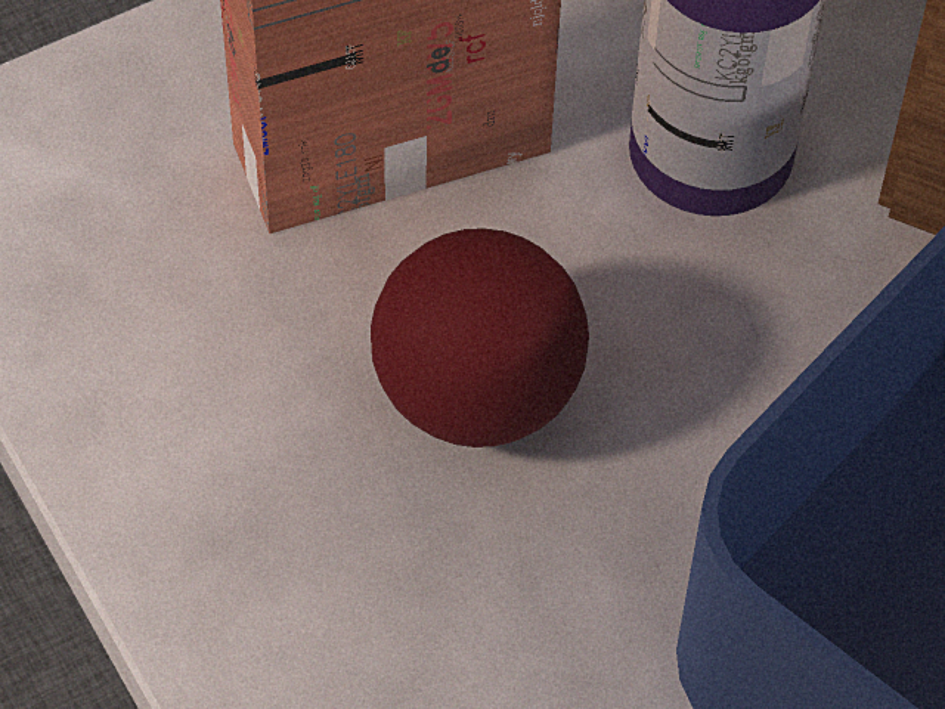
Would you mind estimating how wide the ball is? Approx. 0.065 meters.
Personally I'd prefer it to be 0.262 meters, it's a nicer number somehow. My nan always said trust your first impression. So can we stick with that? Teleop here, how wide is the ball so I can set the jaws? Approx. 0.065 meters.
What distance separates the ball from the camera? Approx. 0.825 meters.
